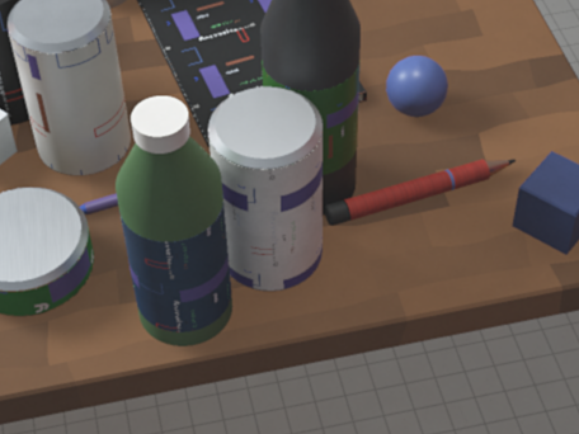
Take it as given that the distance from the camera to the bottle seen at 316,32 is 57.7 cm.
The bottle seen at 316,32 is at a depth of 57.7 cm.
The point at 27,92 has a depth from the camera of 65.1 cm.
